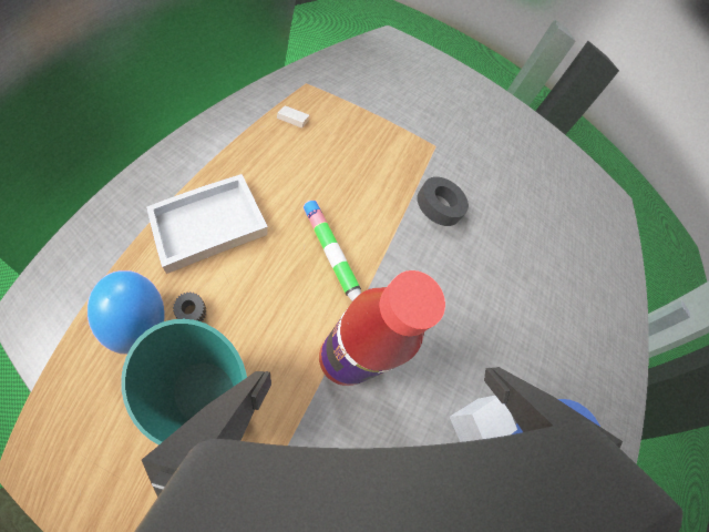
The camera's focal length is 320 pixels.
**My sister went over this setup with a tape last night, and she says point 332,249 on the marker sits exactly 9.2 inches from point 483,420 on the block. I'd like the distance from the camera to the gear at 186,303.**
11.1 inches

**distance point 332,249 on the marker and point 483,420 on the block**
9.2 inches

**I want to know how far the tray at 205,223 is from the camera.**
13 inches

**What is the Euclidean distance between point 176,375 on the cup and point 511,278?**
16.7 inches

